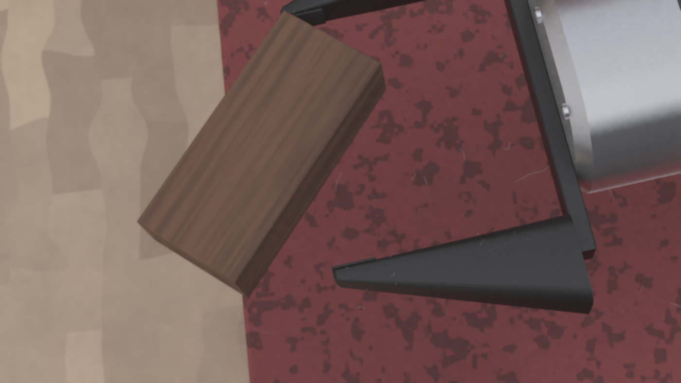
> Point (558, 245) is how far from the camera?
14 inches.
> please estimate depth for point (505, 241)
14.1 inches.
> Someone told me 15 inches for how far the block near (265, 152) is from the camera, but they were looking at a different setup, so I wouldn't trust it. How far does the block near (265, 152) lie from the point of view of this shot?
14.8 inches.
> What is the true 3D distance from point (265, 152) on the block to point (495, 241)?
3.1 inches.
